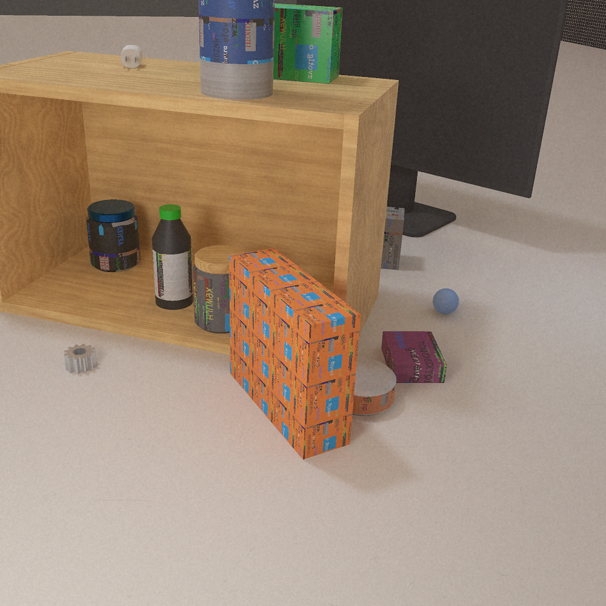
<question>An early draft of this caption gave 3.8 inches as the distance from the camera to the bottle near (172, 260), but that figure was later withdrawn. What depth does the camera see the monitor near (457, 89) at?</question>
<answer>52 inches</answer>
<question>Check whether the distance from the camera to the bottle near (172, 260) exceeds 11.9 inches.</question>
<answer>Yep</answer>
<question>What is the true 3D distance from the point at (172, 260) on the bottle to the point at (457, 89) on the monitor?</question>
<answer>25.6 inches</answer>
